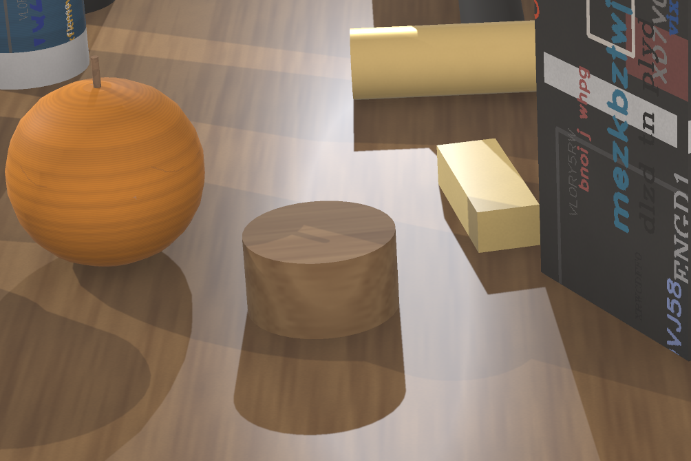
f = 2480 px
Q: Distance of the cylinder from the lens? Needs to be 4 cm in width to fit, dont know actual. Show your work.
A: Real size ≈ 4.6 cm
Endpoints: (245, 274), (396, 265)
Size in pixels = √((396 - 245)² + (274 - 265)²) = 151 px
Depth = focal length · real size / size in pixels = 2480 · 4.6 / 151 = 75.5 cm
